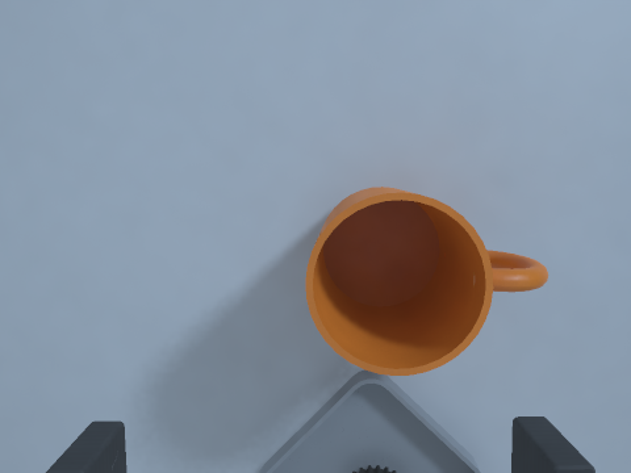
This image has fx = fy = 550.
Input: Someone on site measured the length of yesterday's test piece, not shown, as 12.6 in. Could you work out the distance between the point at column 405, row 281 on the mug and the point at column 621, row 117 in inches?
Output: 6.2 in.
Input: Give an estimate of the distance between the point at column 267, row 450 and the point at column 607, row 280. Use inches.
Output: 9.2 in.
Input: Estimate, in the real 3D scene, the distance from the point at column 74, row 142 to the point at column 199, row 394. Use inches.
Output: 6.9 in.
